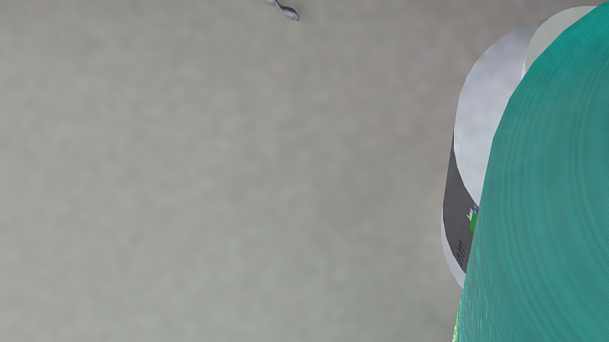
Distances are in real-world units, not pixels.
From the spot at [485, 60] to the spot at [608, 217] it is 19.9 centimeters.
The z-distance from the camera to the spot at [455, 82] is 58.8 centimeters.
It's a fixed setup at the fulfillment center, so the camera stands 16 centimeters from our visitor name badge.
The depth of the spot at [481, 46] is 59.1 centimeters.
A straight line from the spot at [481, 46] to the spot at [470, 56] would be 0.5 centimeters long.
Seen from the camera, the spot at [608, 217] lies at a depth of 30 centimeters.
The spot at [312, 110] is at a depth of 58.6 centimeters.
